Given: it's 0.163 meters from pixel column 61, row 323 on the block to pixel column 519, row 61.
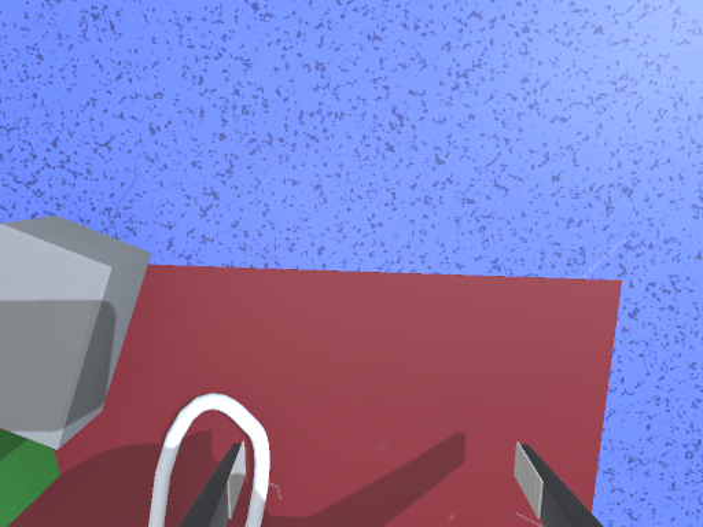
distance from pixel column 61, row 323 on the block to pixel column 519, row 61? 0.163 meters
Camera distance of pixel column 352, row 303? 0.172 meters
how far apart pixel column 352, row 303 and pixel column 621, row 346 0.094 meters
